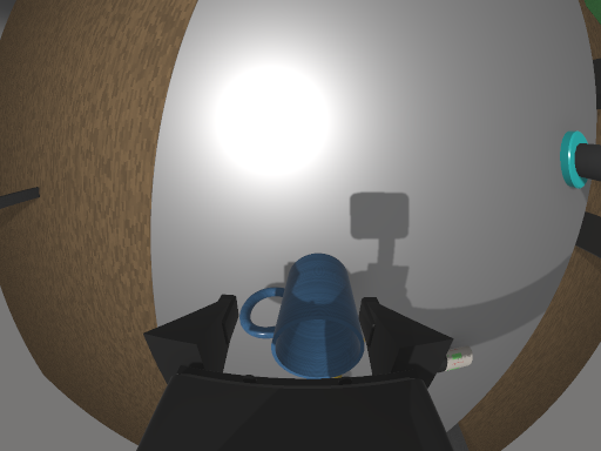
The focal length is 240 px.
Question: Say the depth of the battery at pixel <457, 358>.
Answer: ~25.8 cm

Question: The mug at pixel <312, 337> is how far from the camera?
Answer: ~21.5 cm

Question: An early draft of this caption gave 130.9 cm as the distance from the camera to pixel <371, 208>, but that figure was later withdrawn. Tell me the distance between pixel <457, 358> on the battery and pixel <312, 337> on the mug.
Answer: ~23.4 cm

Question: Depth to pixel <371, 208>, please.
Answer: ~23.8 cm

